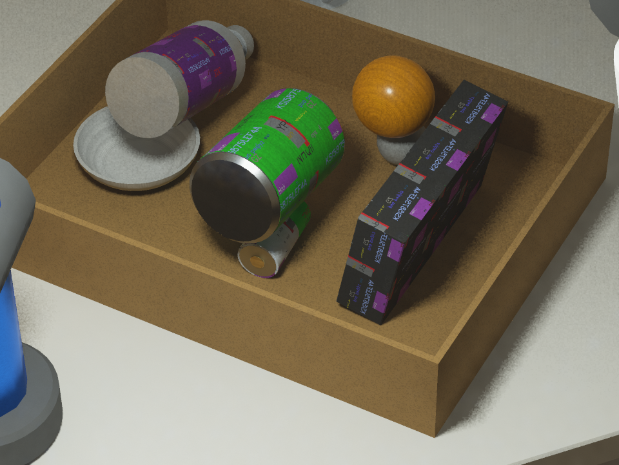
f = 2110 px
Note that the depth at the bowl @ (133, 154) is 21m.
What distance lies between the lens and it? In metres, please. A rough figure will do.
I think there's been a mix-up: it looks like 1.7m, not 21m.
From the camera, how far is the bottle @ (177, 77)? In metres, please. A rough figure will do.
1.6m.
